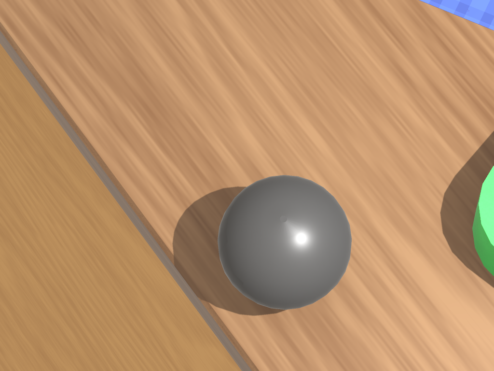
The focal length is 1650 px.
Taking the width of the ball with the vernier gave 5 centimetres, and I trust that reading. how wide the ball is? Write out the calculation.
True span = 5.0 cm, as given
Answer: 5.0 cm
